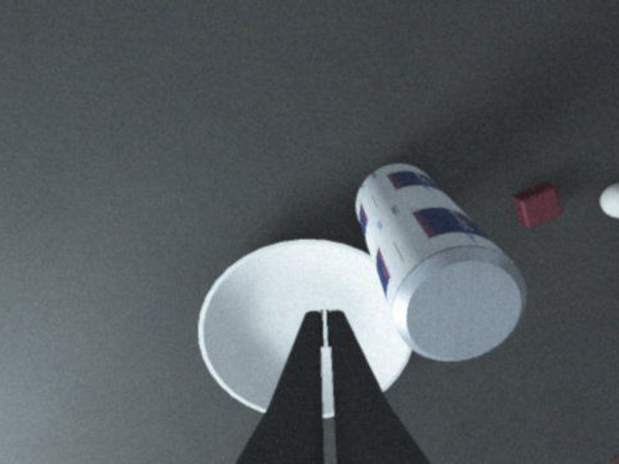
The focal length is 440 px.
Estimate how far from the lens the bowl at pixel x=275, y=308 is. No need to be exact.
32cm
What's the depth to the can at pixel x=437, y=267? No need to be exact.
16cm
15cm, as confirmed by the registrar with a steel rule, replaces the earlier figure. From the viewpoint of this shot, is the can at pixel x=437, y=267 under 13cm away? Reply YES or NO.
NO
